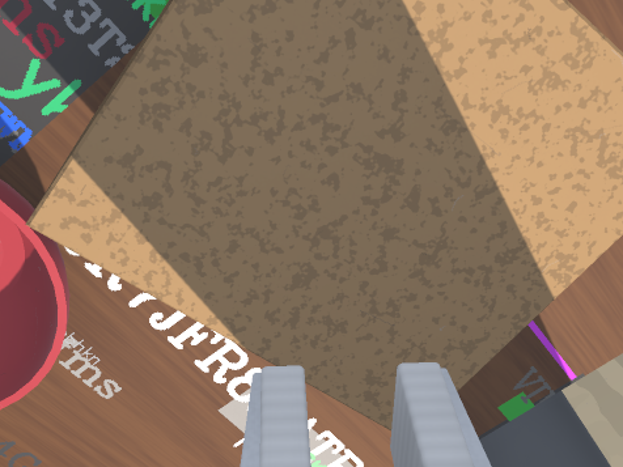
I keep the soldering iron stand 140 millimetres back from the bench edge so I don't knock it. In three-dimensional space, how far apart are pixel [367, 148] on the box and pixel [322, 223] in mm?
22 millimetres
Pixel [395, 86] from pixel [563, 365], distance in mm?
210 millimetres
